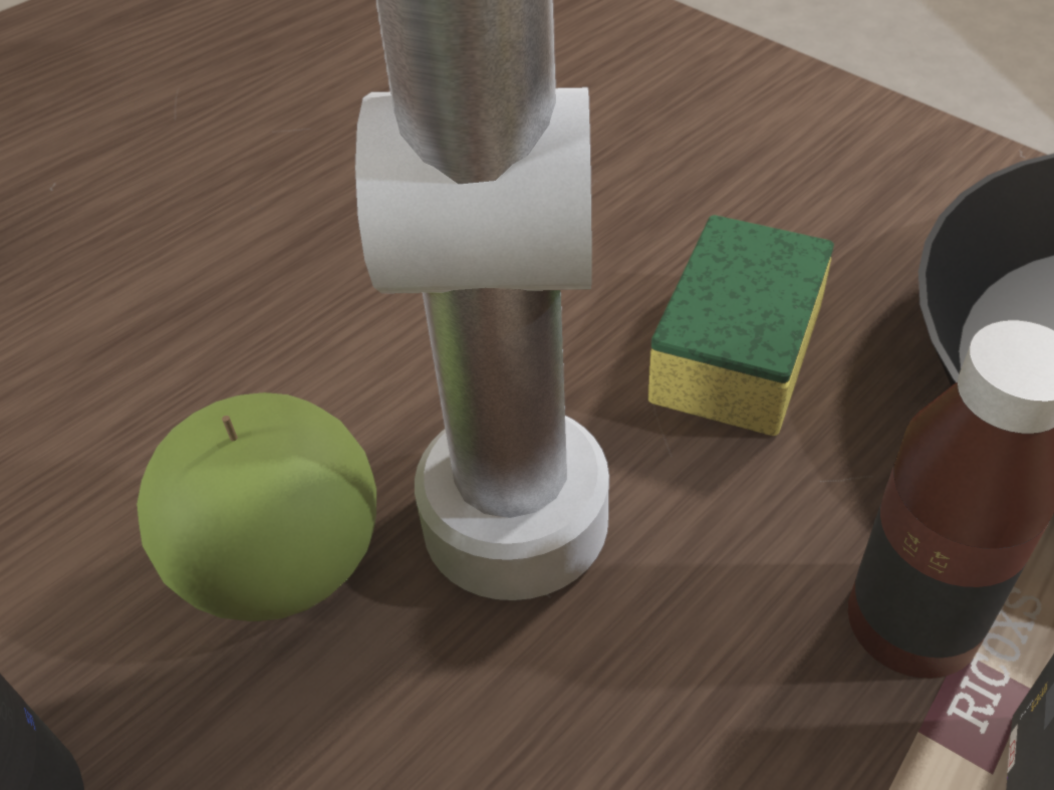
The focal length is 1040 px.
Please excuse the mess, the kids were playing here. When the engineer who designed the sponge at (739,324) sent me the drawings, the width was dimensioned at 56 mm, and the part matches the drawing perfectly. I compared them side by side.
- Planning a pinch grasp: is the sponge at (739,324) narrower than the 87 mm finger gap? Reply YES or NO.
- YES
